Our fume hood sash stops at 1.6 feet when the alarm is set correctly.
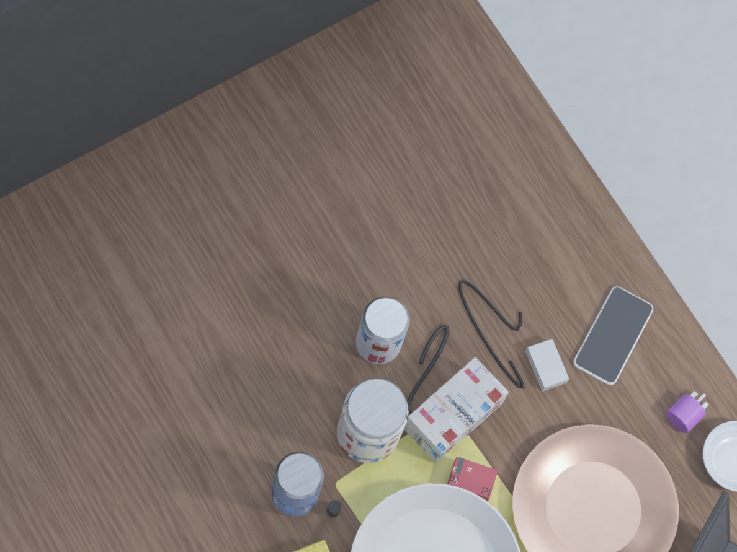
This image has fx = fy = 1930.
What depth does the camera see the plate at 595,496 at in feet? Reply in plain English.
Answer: Measured from the camera, the plate at 595,496 is 9 feet away.
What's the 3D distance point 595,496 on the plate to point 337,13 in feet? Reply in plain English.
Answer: The vector from point 595,496 on the plate to point 337,13 has a length of 2.7 feet.
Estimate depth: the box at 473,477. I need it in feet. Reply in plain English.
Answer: In camera coordinates, the box at 473,477 has a depth of 8.9 feet.
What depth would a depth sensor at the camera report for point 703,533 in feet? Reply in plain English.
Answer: Point 703,533 has a depth from the camera of 8.3 feet.
